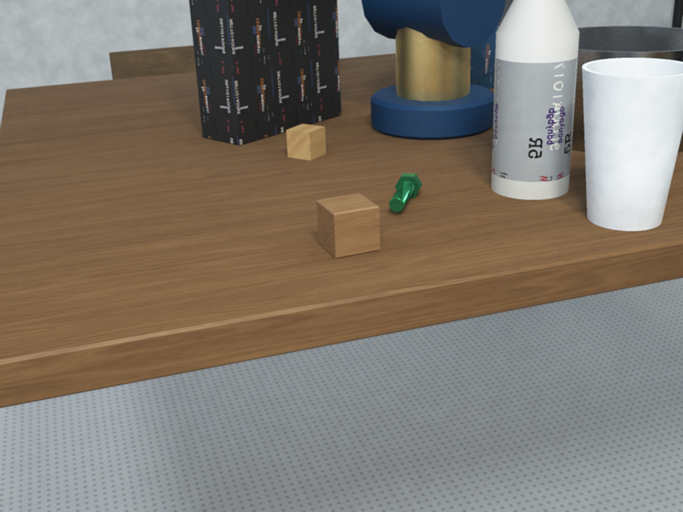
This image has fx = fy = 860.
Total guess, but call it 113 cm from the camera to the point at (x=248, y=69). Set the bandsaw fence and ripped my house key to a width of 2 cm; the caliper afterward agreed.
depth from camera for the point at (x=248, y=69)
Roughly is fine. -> 86 cm
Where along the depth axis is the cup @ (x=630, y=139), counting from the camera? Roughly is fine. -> 59 cm
